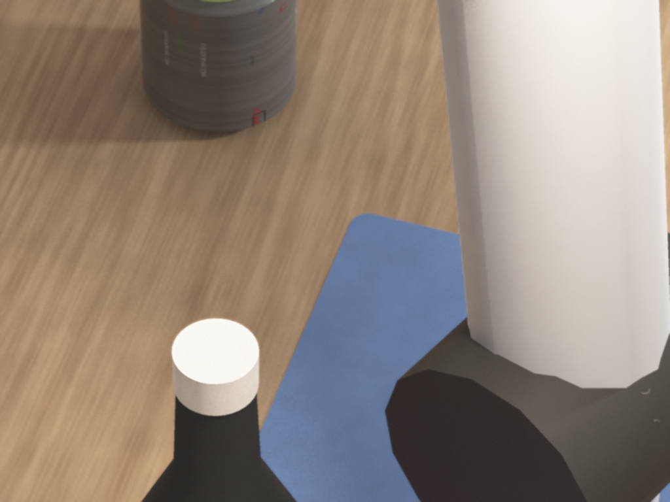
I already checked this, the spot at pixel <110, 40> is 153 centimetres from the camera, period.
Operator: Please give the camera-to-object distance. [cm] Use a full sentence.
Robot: In camera coordinates, the spot at pixel <110, 40> has a depth of 153 centimetres.
